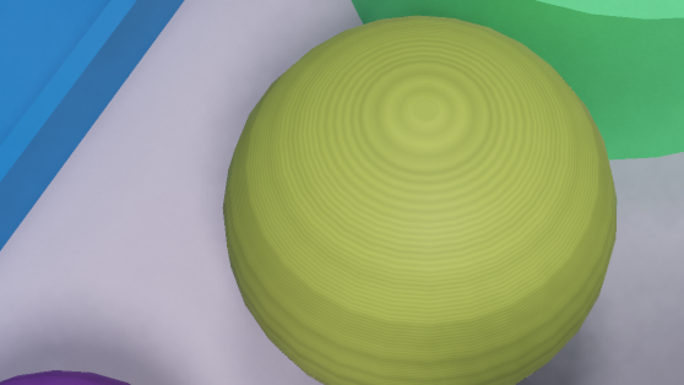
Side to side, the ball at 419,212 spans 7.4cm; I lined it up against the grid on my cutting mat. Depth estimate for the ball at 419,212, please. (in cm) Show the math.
True span = 7.4 cm (given)
Endpoints: (272, 341), (568, 85)
Apparent span = √((568 - 272)² + (341 - 85)²) = 391 px
Focal length ≈ 1540 px
Distance from the camera = focal length · true span / apparent span = 1540 · 7.4 / 391 = 29.1 cm
